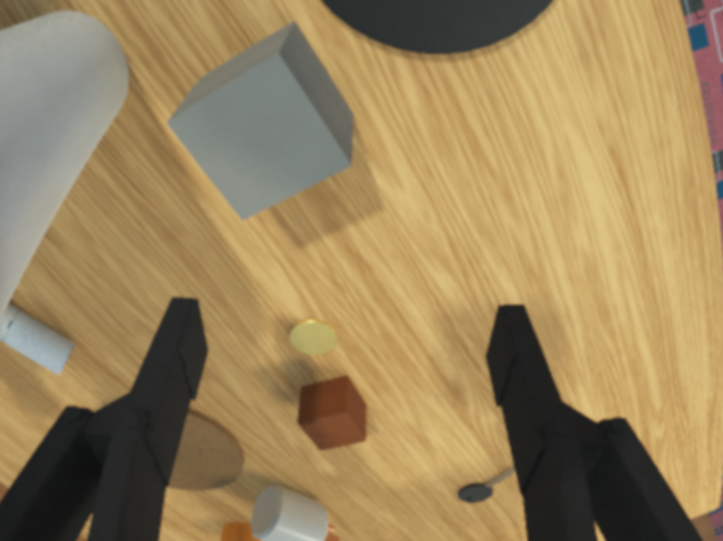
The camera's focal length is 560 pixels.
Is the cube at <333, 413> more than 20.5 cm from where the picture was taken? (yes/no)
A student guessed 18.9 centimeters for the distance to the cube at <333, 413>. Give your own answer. Yes
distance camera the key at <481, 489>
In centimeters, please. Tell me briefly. Approximately 33.5 cm.
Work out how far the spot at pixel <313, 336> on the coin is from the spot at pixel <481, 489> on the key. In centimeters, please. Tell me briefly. ~17 cm
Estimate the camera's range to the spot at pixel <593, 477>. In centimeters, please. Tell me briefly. 12.7 cm or so.
